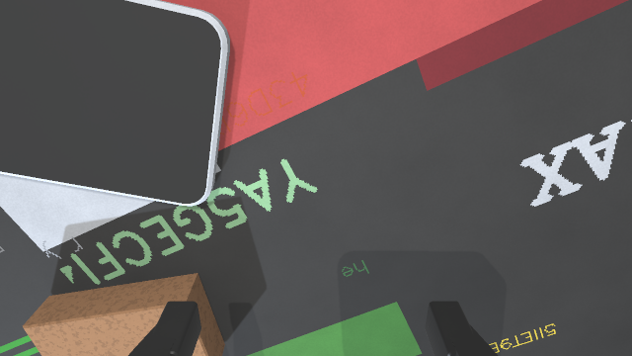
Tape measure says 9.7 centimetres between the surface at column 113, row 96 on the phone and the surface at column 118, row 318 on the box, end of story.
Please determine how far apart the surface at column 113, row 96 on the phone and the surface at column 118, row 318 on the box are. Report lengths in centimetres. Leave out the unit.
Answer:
9.7
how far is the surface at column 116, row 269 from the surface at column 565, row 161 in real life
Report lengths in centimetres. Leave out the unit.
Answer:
21
